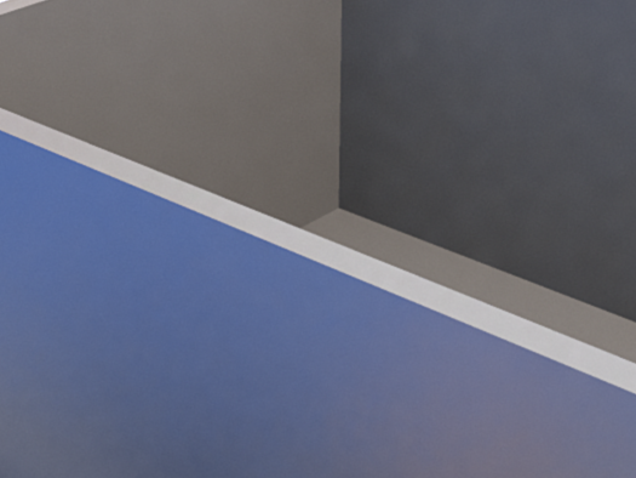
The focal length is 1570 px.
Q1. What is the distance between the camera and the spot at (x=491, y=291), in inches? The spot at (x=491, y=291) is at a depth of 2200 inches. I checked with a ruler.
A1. It looks closer to 30.3 inches, so I'd double-check that 2200 inches.

